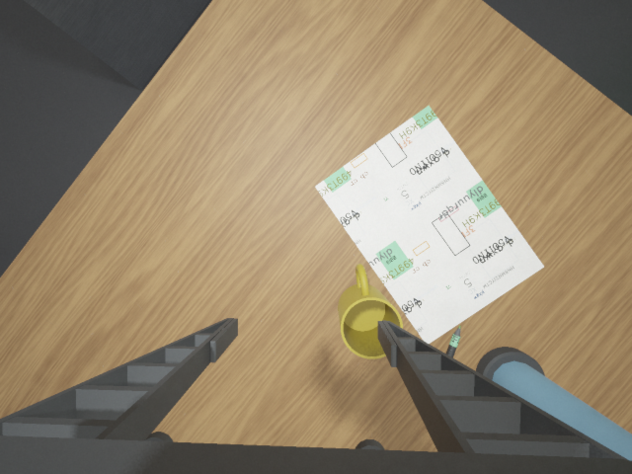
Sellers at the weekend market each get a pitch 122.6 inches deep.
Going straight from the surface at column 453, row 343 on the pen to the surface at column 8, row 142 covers 77.7 inches.
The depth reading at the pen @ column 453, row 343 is 15.2 inches.
